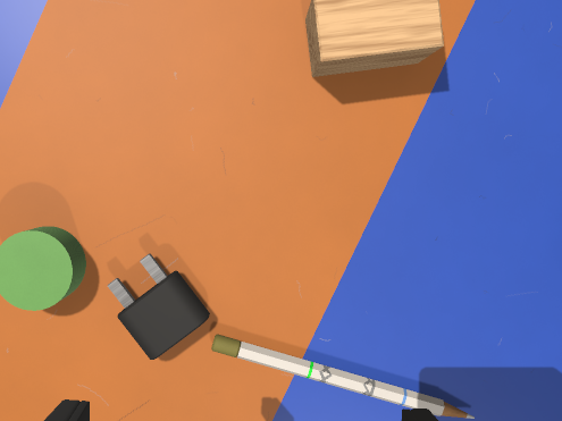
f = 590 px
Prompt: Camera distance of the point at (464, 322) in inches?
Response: around 13.2 in

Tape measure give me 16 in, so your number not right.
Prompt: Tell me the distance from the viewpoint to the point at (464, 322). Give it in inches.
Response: 16 in

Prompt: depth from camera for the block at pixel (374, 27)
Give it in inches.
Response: around 13.1 in

